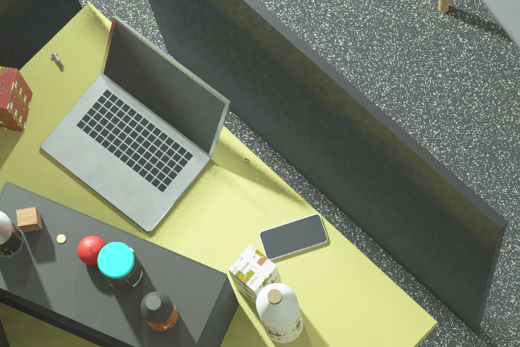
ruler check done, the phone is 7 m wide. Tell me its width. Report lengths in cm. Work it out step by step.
7 m can't be right, so I'll go by the picture.
Depth ≈ 395.5 cm
Opposite edges: (288, 222), (298, 251)
Apparent span = √((298 − 288)² + (251 − 222)²) = 31 px
Focal length ≈ 1750 px
Real span = depth × apparent span ÷ focal length = 395.5 × 31 ÷ 1750 = 7.0 cm
